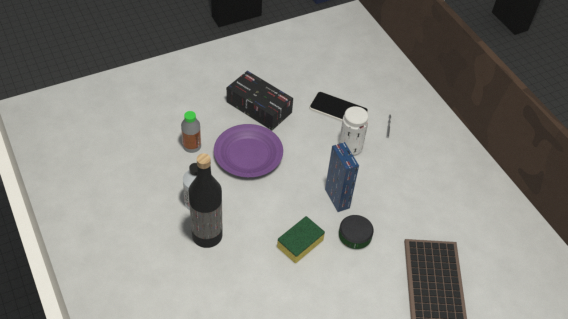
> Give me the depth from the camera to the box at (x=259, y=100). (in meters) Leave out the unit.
2.01
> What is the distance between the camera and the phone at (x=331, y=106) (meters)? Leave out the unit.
2.09
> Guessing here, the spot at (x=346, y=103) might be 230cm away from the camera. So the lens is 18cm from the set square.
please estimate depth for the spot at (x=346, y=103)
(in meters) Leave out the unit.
2.1
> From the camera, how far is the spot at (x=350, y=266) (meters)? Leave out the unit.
1.76
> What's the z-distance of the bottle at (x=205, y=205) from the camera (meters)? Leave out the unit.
1.64
